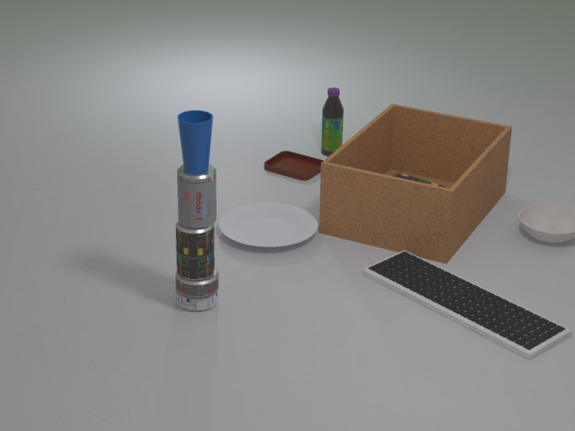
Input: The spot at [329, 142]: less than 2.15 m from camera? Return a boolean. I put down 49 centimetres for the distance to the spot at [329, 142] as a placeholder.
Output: False.
